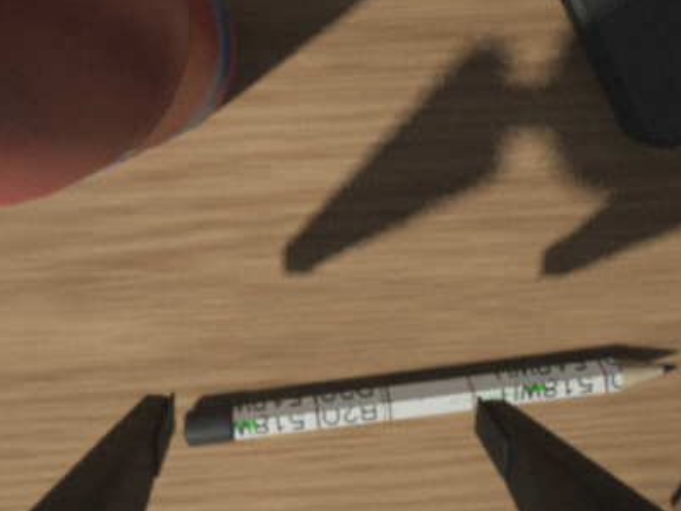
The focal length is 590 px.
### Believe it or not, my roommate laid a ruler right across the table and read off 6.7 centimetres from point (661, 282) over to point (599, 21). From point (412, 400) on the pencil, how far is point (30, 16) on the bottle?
~12.9 centimetres

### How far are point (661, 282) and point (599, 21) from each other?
6.7 centimetres

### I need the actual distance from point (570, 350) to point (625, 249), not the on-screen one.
~2.9 centimetres

